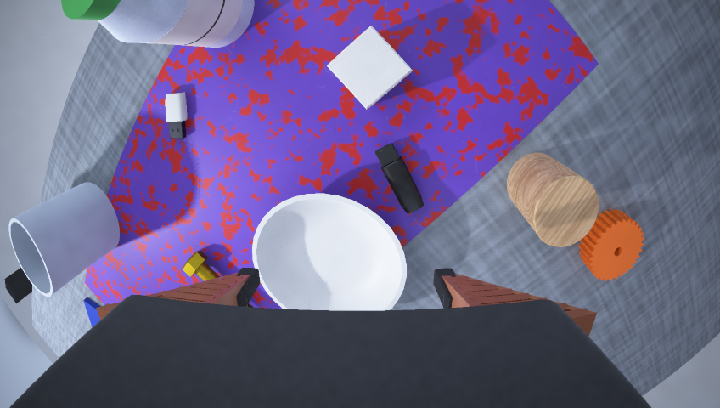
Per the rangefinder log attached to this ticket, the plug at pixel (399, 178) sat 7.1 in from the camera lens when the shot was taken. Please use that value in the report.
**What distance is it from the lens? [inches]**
7.1 in

